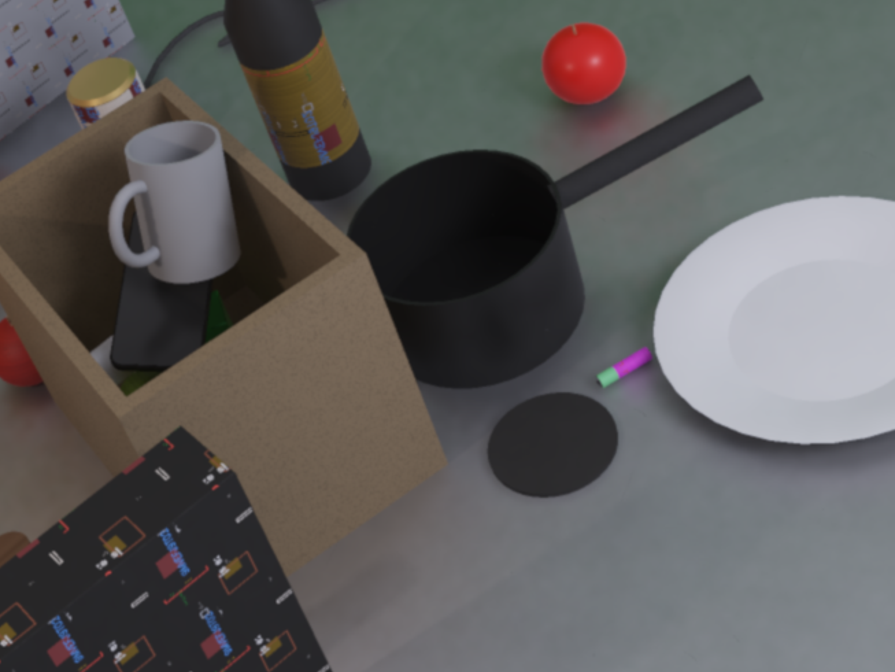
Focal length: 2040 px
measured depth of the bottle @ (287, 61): 5.5ft.
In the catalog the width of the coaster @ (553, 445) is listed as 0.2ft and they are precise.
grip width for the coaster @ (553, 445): 0.2ft.
